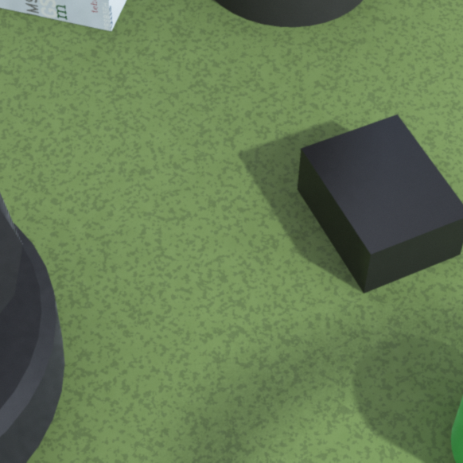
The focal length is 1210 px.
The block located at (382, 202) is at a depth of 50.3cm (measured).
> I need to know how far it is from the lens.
50.3cm.
